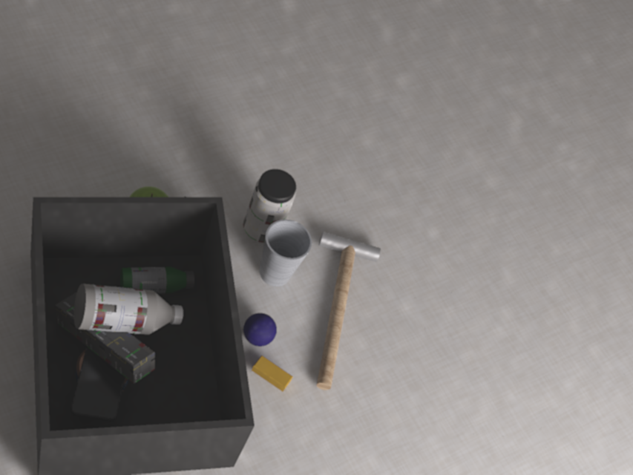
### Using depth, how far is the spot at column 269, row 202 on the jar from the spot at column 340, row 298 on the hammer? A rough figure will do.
~0.2m

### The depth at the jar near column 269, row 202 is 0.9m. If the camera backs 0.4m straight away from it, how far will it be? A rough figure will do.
1.3m

